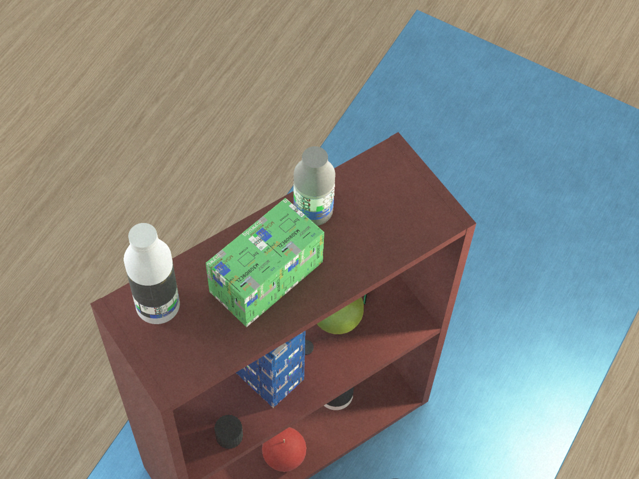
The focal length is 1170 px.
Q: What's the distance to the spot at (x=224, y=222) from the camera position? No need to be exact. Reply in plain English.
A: Measured from the camera, the spot at (x=224, y=222) is 2.9 metres away.
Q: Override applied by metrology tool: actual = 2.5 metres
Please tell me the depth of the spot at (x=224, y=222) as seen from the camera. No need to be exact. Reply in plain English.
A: Along the camera's viewing axis, the spot at (x=224, y=222) is 2.5 metres out.
